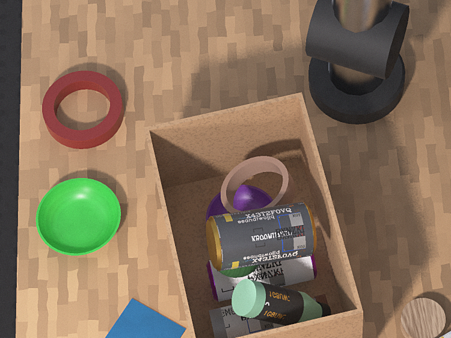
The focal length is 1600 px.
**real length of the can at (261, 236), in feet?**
0.4 feet

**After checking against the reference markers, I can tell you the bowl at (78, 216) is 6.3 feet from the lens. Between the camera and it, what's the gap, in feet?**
6.3 feet

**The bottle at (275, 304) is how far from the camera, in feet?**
5.7 feet

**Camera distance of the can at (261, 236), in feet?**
5.7 feet

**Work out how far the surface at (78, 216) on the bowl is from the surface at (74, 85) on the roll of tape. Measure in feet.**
0.6 feet

